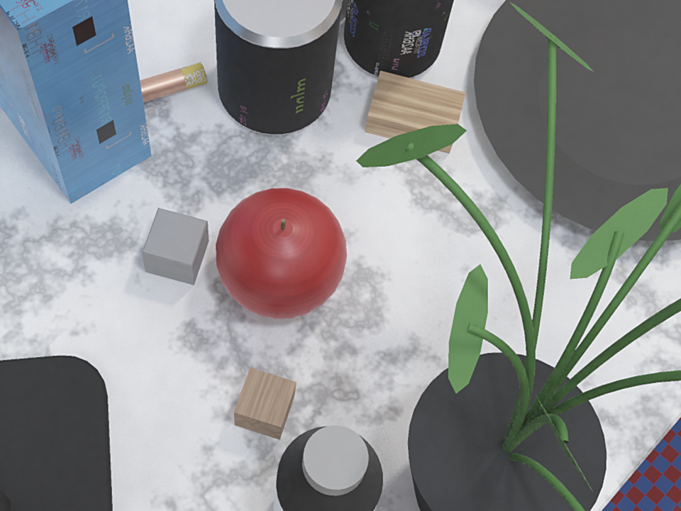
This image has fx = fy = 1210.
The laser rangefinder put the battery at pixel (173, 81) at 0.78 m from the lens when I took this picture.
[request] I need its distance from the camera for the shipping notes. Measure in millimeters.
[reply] 780 mm
